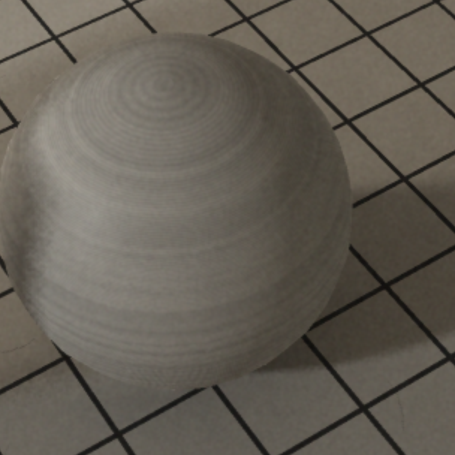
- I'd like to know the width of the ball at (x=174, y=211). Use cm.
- 6.4 cm or so.
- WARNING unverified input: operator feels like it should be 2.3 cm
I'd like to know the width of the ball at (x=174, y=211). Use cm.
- Close to 6.4 cm.
